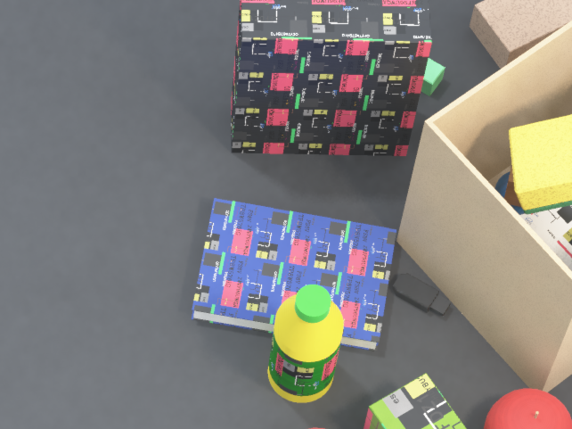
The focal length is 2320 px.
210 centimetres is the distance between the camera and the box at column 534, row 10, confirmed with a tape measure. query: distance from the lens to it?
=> 210 centimetres
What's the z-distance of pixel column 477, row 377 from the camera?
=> About 197 centimetres
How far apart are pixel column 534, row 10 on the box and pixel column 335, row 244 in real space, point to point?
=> About 30 centimetres
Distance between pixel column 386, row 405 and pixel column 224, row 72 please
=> About 38 centimetres
